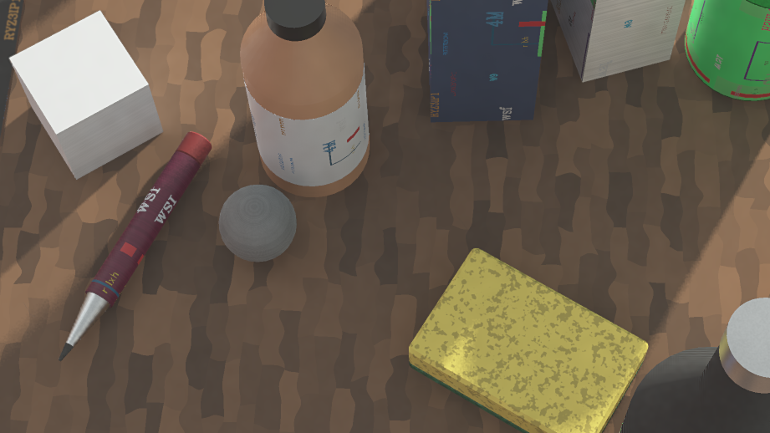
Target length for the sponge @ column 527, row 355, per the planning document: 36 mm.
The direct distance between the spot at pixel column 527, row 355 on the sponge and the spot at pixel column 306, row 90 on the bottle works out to 183 mm.
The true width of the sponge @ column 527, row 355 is 74 mm.
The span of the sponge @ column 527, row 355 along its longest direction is 110 mm.
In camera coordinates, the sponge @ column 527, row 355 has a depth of 860 mm.
